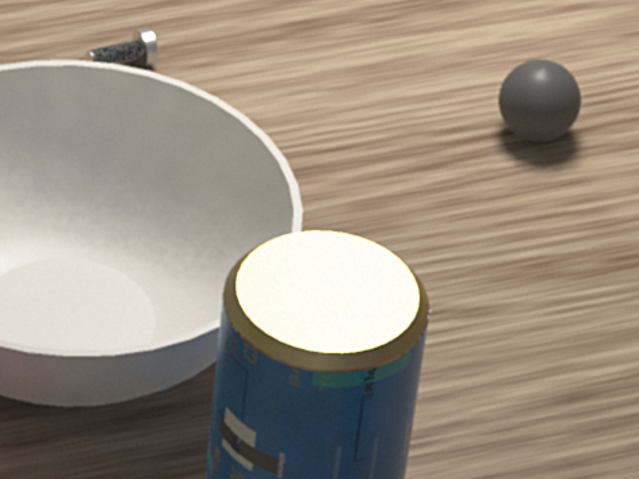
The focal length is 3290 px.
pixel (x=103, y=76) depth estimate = 48.4 inches
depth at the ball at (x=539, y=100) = 50.9 inches
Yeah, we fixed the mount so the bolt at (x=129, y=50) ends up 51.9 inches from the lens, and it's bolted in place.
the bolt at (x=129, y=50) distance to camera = 51.9 inches
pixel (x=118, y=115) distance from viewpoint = 48.6 inches
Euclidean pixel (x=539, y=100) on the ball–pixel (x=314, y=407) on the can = 11.4 inches
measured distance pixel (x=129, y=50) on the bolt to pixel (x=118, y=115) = 3.5 inches
